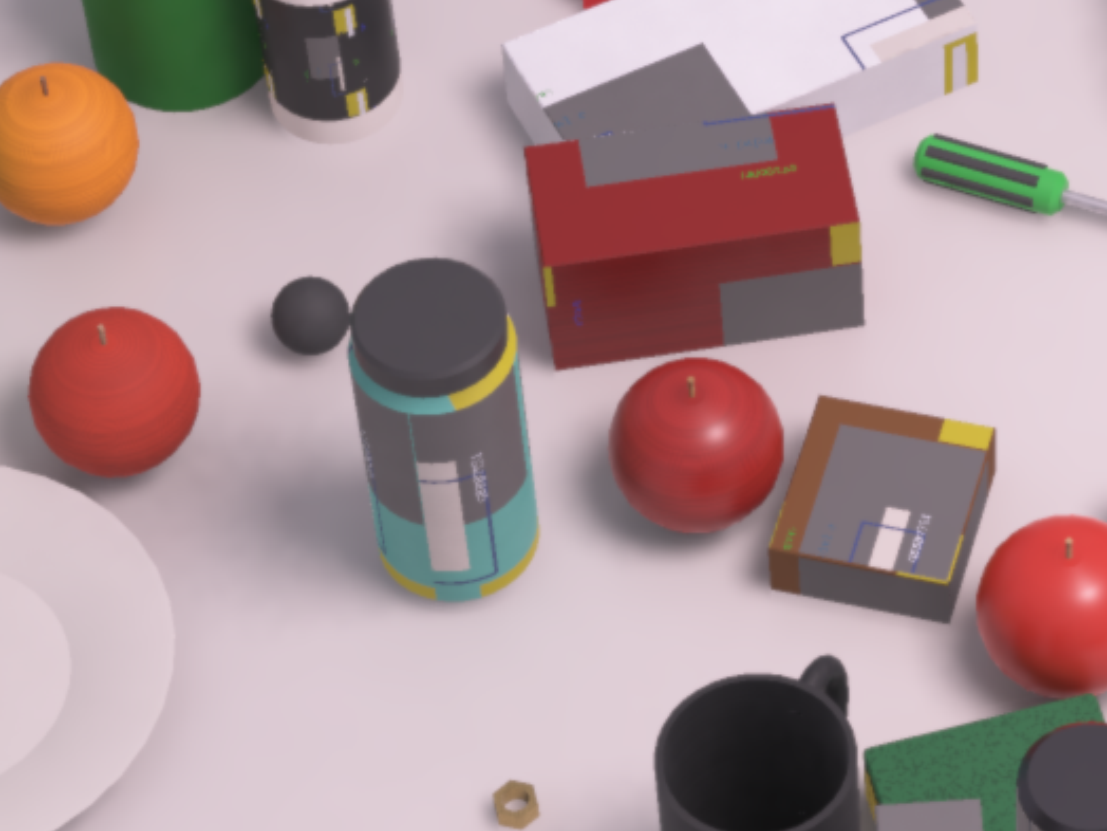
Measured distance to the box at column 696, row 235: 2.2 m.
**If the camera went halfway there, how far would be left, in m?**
1.1 m

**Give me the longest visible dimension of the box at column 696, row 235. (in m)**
0.13 m

